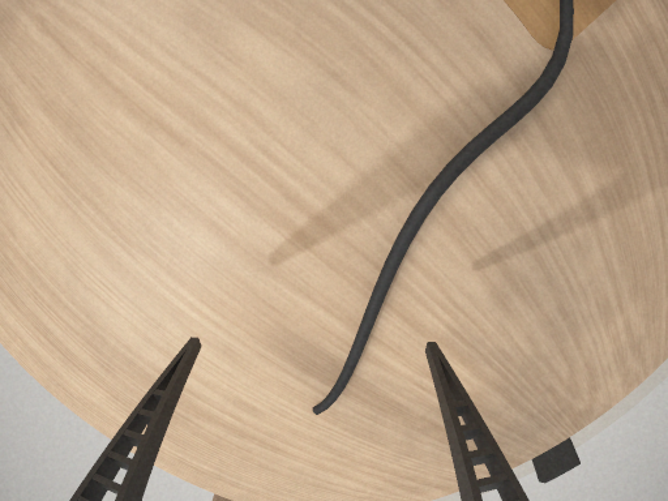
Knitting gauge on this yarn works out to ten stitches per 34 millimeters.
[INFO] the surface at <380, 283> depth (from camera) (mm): 118
